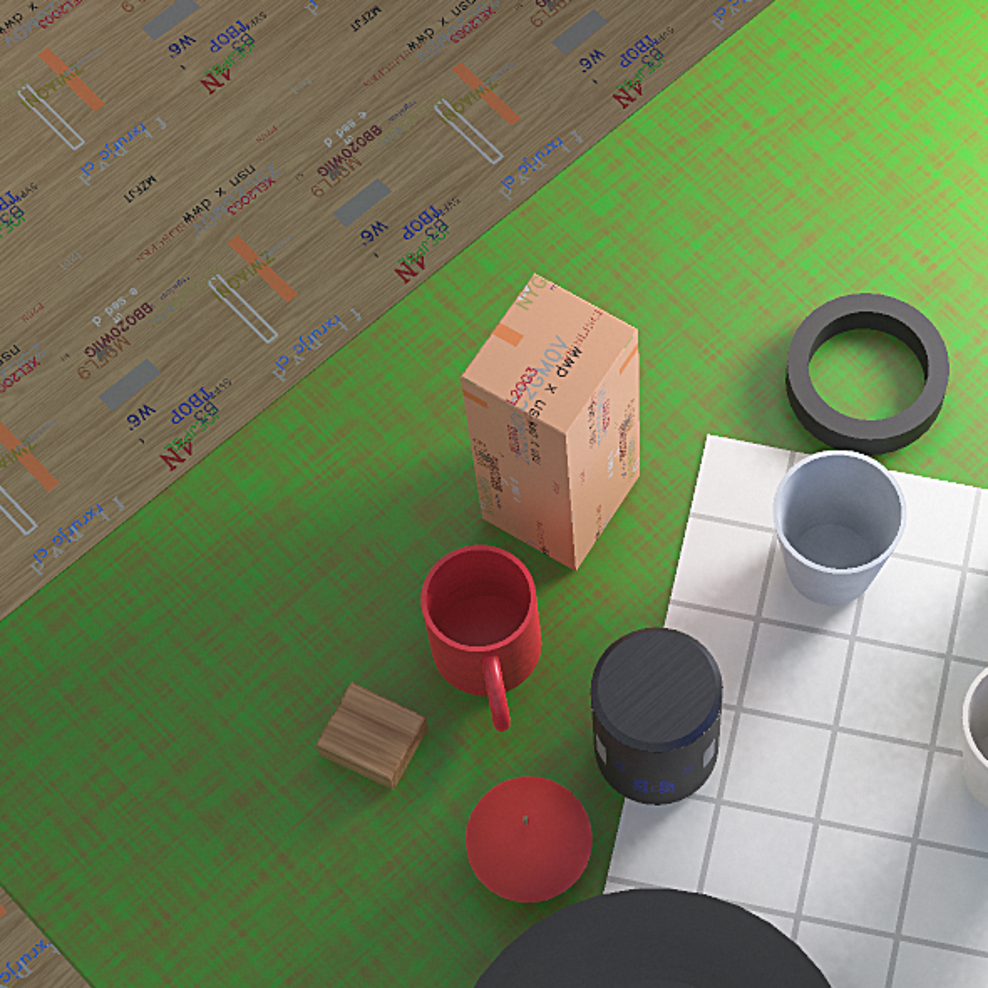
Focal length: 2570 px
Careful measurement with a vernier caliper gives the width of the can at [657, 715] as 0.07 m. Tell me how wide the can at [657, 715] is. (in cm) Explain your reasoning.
True span ≈ 7.0 cm (your figure)
No estimate is needed, so the answer is 7.0 cm.
